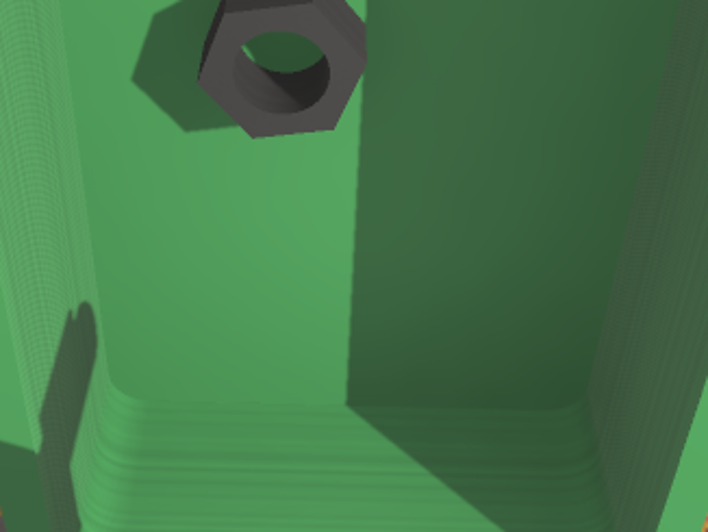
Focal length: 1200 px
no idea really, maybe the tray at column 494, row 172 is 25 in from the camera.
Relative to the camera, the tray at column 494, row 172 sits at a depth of 7 in.
